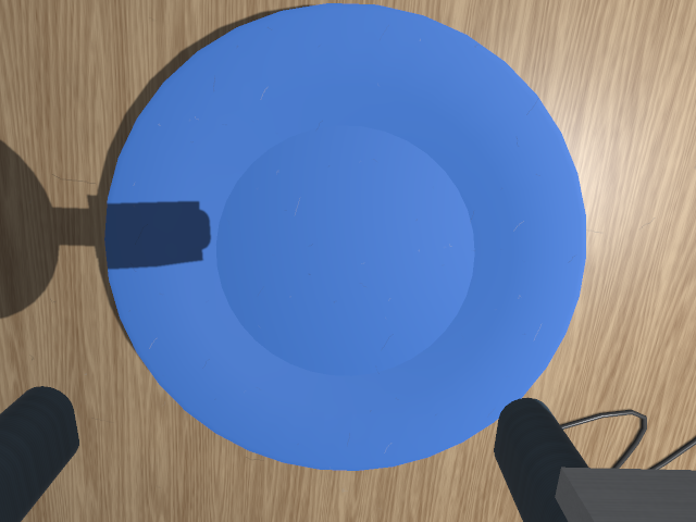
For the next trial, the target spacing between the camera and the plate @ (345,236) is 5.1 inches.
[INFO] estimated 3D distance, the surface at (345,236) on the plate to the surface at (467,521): 8.7 inches
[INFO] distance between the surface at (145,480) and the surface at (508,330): 10.4 inches
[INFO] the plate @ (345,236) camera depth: 10.6 inches
